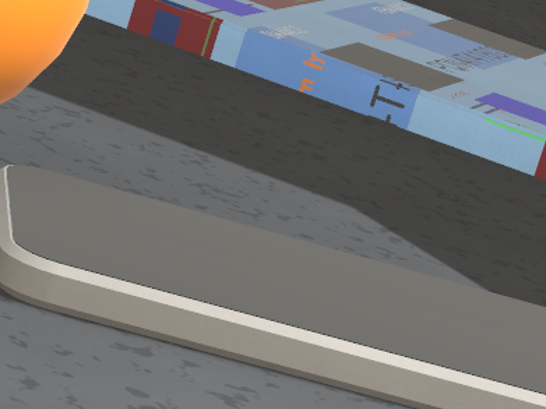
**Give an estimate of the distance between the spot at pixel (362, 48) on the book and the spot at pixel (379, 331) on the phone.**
about 29.4 cm

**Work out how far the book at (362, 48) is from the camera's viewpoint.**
about 83 cm

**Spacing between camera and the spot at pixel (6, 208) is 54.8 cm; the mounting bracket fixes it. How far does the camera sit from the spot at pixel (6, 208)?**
54.8 cm

